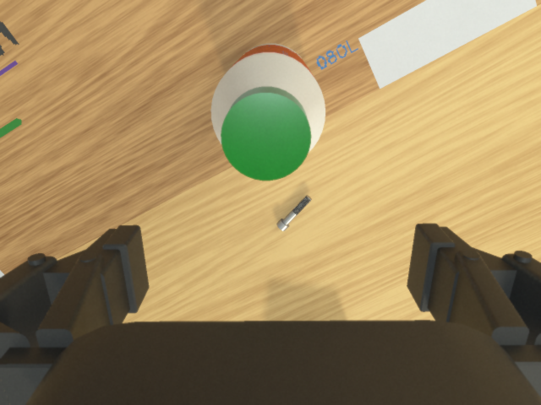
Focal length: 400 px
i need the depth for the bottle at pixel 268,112 Approx. 0.129 m
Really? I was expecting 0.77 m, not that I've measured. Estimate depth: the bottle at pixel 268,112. Approx. 0.129 m
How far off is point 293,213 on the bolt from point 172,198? Approx. 0.083 m
